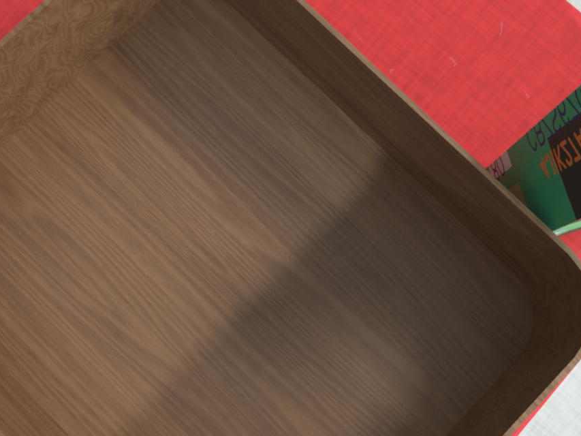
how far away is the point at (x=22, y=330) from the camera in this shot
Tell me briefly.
413 millimetres.

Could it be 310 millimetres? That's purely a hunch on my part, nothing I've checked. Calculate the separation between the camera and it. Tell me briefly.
Its depth is about 413 millimetres.

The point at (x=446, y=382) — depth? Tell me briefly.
Roughly 413 millimetres from the viewpoint.

